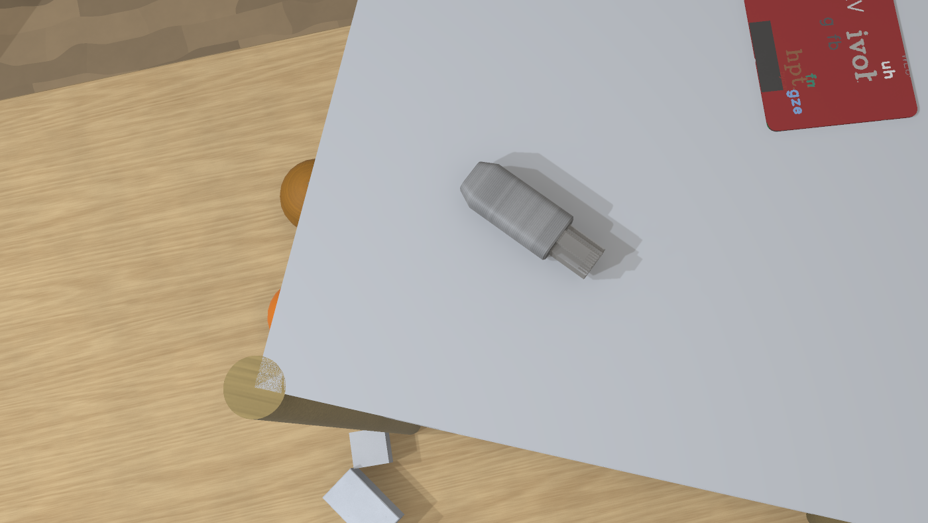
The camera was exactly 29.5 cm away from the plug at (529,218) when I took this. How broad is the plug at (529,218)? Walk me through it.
Depth = 29.5 cm (from the question)
Opposite edges: (516, 241), (547, 198)
Apparent span = √((547 - 516)² + (241 - 198)²) = 53 px
Focal length ≈ 860 px
Physical span = depth × apparent span / focal length = 29.5 × 53 / 860 = 1.8 cm
